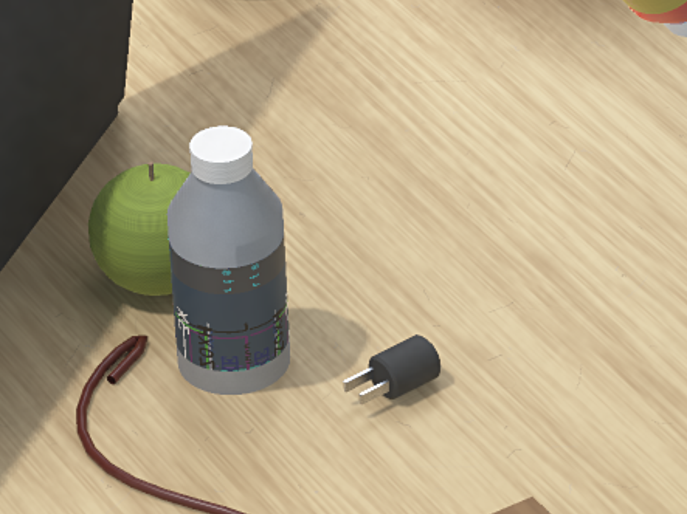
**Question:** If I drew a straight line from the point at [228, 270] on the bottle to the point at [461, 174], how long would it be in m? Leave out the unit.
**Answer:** 0.23

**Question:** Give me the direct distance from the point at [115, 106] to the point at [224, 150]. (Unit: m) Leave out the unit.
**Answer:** 0.26

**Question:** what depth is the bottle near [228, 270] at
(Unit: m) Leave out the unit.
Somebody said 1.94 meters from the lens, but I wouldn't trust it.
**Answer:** 2.06

